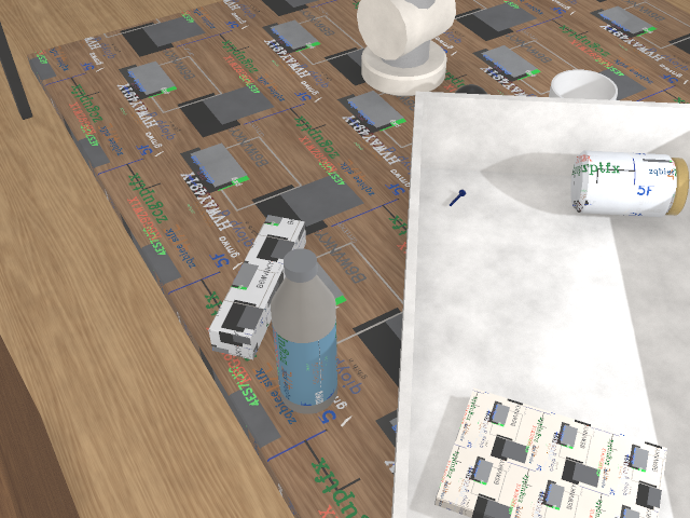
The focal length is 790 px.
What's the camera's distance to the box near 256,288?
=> About 89.1 cm
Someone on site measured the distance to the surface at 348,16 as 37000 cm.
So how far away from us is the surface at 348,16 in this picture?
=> Roughly 140.2 cm. The 37000 cm figure must have the wrong number or unit.
